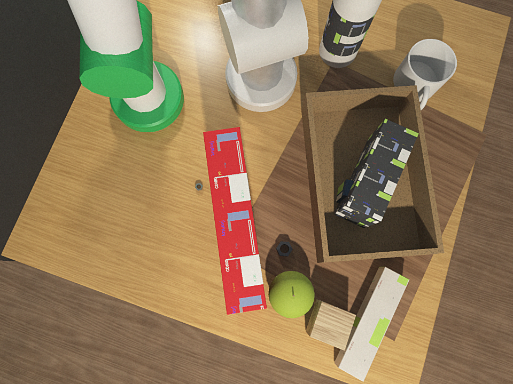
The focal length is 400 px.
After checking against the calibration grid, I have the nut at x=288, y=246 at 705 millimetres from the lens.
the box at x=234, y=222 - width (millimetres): 52
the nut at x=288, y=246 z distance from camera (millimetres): 705
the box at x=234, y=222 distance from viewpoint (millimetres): 540
